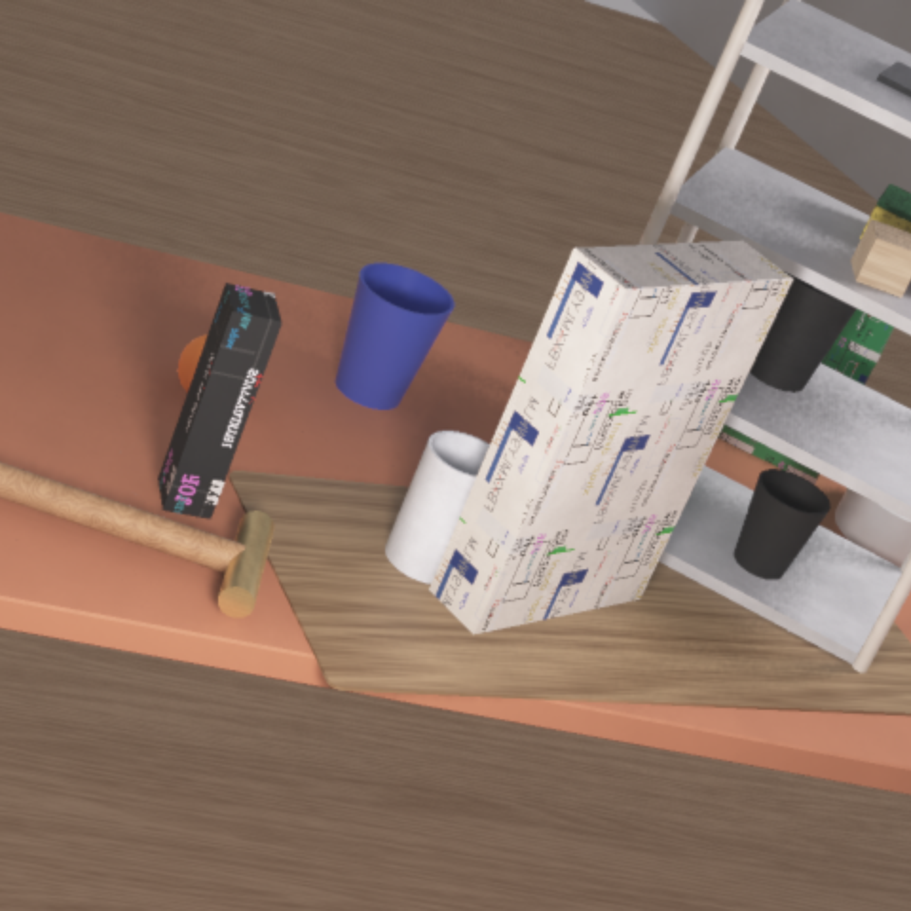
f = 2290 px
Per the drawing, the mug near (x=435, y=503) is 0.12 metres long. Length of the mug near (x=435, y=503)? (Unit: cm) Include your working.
Physical span ≈ 12.0 cm (given)
Answer: 12.0 cm
